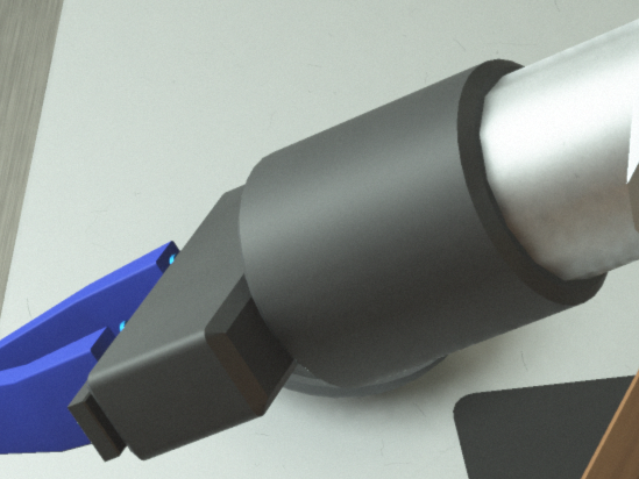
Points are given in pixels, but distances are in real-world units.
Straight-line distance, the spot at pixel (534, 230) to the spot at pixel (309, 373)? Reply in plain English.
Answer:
The distance is about 52.3 centimeters.
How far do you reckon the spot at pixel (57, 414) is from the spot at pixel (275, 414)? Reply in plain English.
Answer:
I'd say 43 centimeters.
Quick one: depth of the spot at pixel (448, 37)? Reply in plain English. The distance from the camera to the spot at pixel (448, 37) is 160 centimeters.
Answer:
That's given as 160 centimeters.
